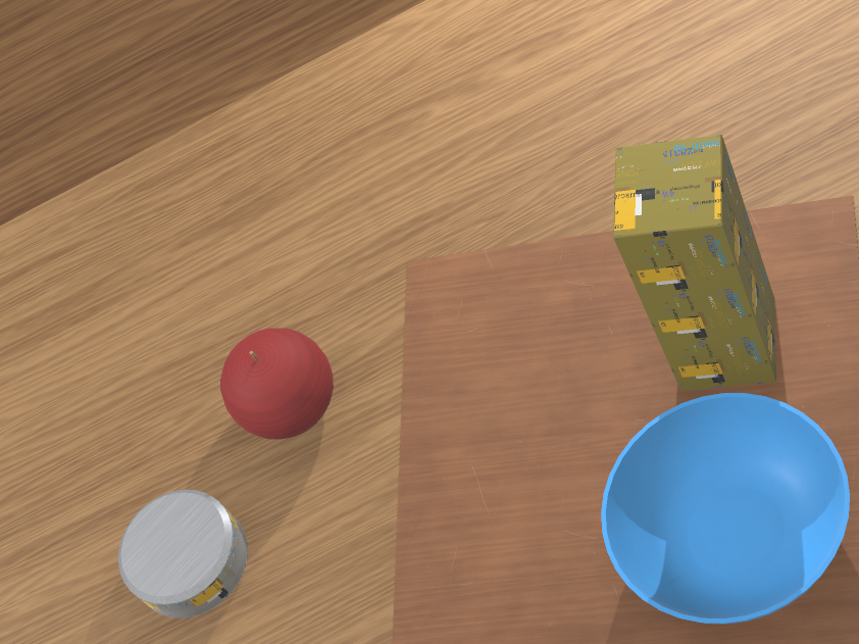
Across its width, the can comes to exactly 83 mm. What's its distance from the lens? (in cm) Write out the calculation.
Physical size: about 8.3 cm, as given
Opposite edges: (140, 597), (227, 510)
Size in pixels = sqrt((227 - 140)^2 + (597 - 510)^2) = 123 px
Focal length: about 1910 px
Distance from the camera = focal length * physical size / size in pixels = 1910 * 8.3 / 123 = 128.9 cm
